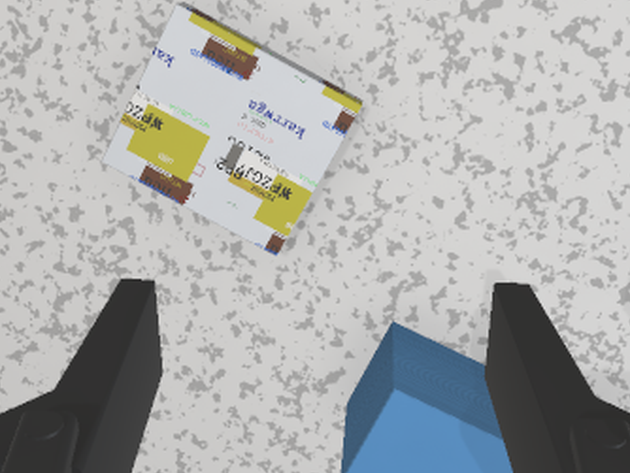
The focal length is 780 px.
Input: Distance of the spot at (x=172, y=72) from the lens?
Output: Approx. 490mm.
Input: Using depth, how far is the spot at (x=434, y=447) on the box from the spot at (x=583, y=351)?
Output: Approx. 143mm.
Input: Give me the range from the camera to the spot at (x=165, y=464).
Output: Approx. 614mm.
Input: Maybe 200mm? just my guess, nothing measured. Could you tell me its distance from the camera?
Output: Approx. 614mm.
